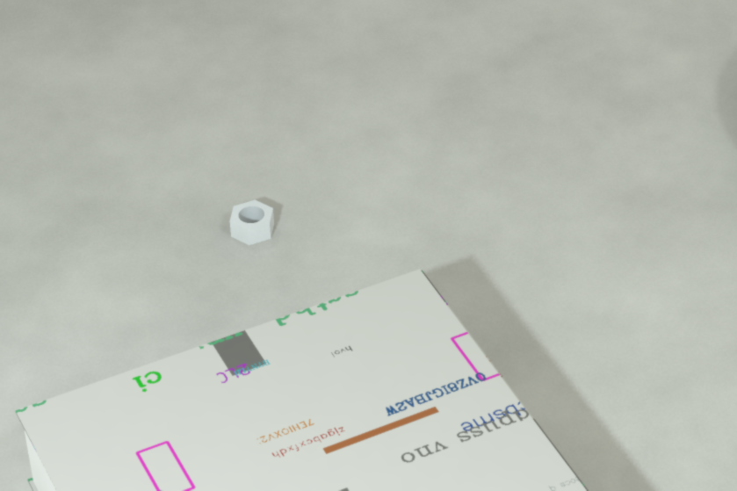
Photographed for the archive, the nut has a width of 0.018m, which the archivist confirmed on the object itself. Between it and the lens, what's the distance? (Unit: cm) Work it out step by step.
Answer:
Real size ≈ 1.8 cm (as stated)
Edges: (230, 222), (273, 222)
Apparent size = 273 - 230 = 43 px
Focal length ≈ 2430 px
Distance = focal length × real size / apparent size = 2430 × 1.8 / 43 = 101.7 cm
